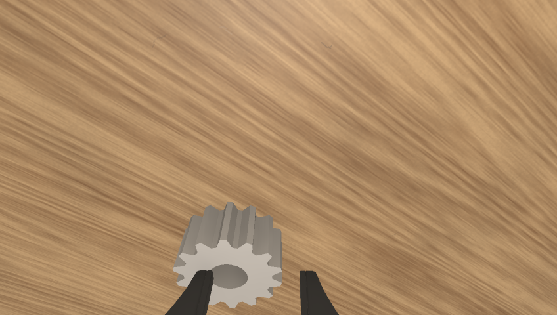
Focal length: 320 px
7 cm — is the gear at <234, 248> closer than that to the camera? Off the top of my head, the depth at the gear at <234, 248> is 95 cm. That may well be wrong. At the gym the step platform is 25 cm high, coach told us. no
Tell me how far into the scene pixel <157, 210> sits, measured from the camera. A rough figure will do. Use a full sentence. In camera coordinates, pixel <157, 210> has a depth of 12 cm.
